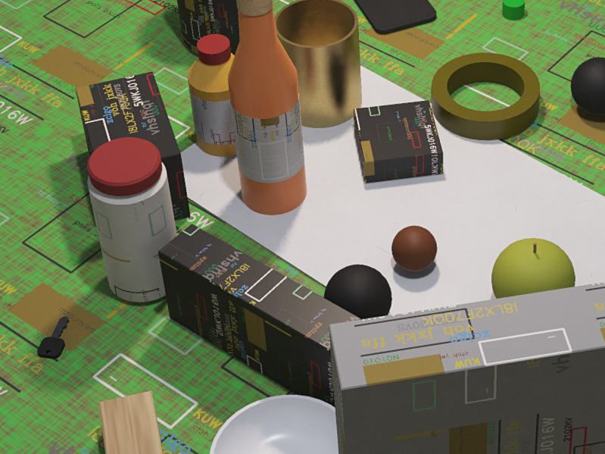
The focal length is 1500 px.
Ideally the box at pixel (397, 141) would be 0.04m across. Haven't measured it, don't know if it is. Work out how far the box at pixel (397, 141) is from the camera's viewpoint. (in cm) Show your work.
Physical size ≈ 7.5 cm
Edge pixels: (358, 146), (437, 136)
Size in pixels = √((437 - 358)² + (146 - 136)²) = 80 px
Depth = focal length · physical size / size in pixels = 1500 · 7.5 / 80 = 140.6 cm
